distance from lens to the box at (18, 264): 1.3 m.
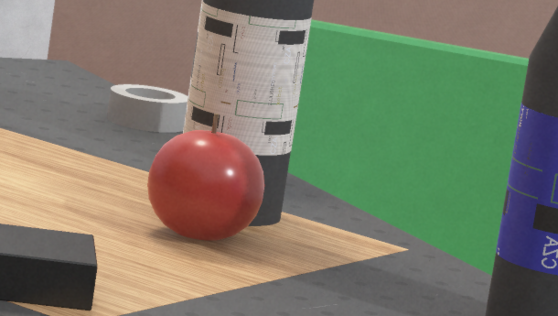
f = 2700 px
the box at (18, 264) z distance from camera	1.3 m
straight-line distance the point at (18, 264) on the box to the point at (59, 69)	0.6 m
